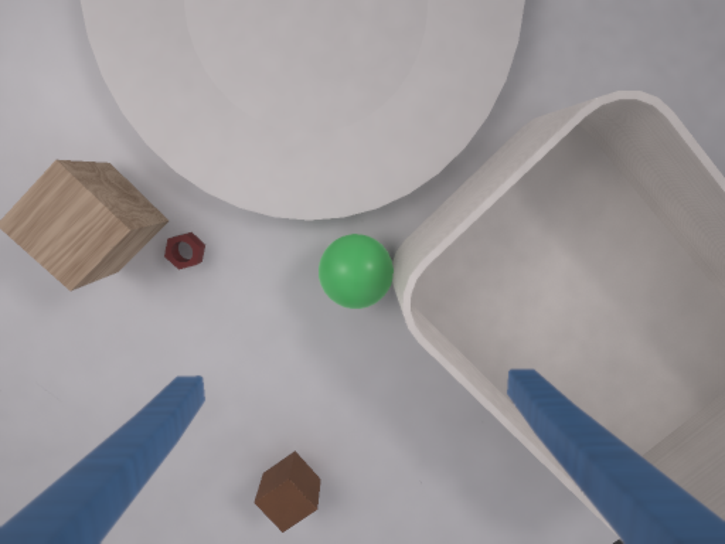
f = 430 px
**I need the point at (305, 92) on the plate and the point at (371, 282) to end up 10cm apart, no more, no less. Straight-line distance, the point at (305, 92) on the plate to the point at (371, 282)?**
11.3cm

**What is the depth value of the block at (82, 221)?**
21.2cm

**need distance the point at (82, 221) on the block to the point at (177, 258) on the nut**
5.5cm

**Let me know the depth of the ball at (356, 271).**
22.4cm

